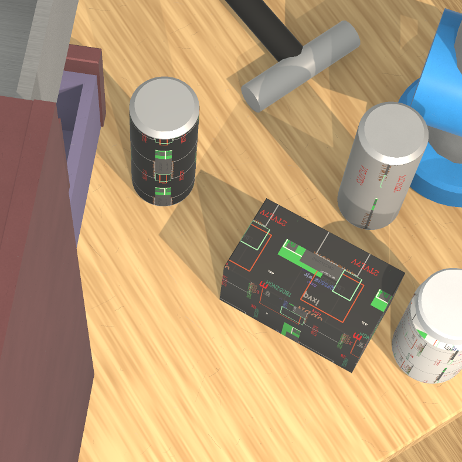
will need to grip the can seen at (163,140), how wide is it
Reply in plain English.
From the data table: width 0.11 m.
In reality, the can seen at (163,140) is 0.11 m wide.
